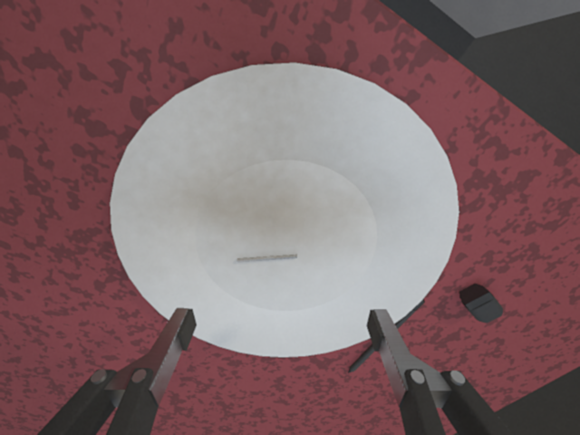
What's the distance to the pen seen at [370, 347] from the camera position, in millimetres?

266 mm

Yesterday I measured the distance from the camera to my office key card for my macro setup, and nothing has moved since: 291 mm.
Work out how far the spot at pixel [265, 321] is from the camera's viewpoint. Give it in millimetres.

235 mm

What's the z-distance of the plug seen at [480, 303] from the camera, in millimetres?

217 mm

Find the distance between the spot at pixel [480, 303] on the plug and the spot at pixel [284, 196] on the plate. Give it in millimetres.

205 mm

